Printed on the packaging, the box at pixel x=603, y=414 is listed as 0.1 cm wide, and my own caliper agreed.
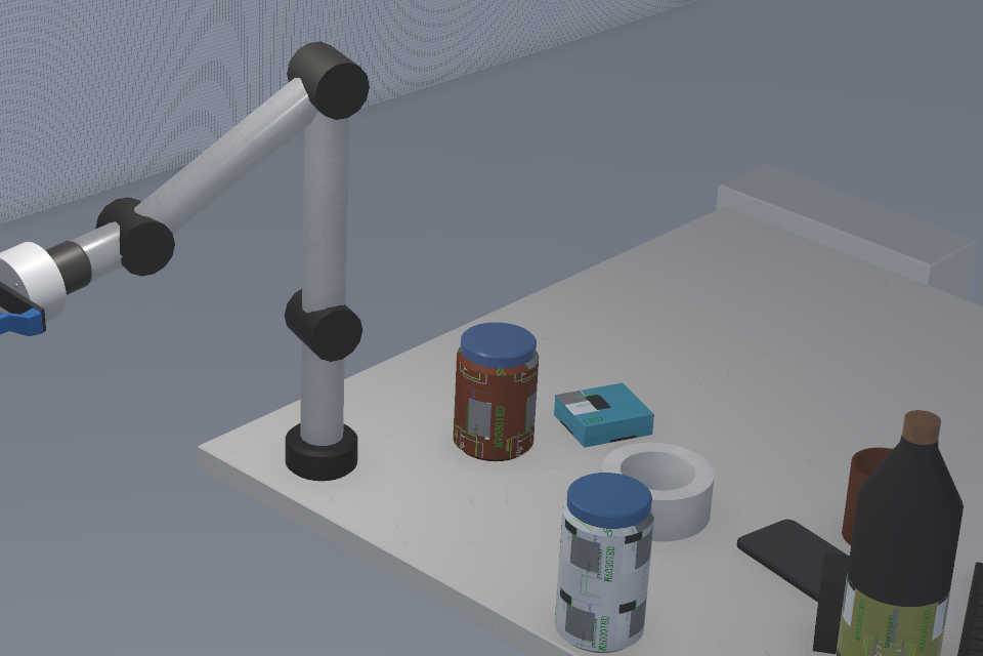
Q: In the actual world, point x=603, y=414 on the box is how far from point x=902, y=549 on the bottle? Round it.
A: 0.6 meters
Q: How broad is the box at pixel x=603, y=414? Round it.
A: That 0.1 cm doesn't fit this picture. I'd estimate 0.1 meters.
